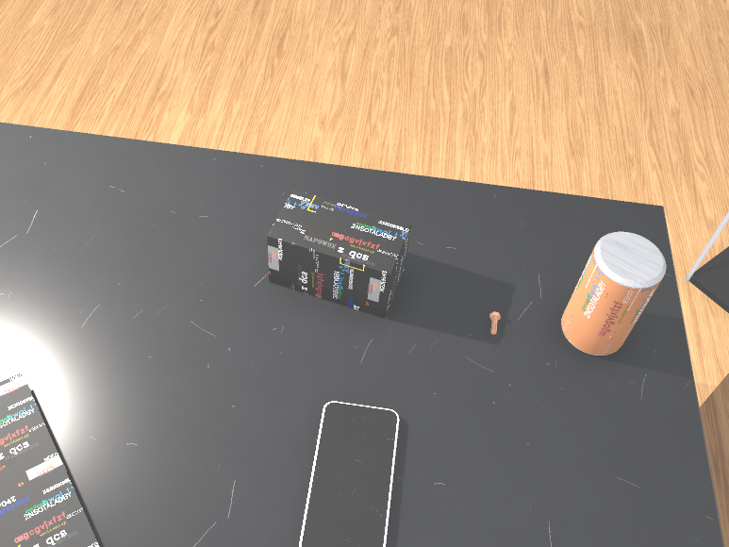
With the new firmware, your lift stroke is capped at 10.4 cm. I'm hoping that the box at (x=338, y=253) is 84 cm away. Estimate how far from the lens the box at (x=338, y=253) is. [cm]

75.1 cm.

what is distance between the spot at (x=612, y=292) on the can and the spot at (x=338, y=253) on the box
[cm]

25.7 cm.

